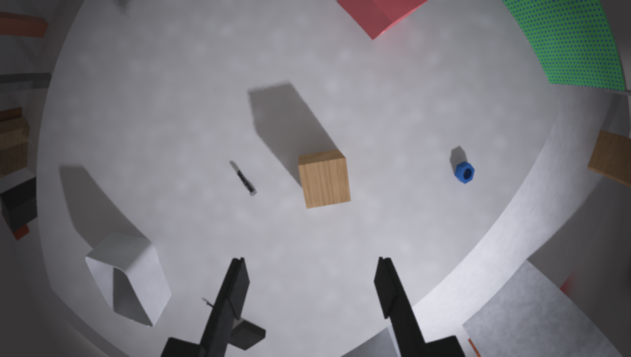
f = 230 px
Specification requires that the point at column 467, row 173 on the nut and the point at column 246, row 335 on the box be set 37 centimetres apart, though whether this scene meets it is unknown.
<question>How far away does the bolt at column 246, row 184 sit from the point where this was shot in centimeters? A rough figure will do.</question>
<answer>~25 centimetres</answer>
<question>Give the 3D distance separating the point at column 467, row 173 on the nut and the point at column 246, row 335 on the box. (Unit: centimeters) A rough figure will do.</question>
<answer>~45 centimetres</answer>
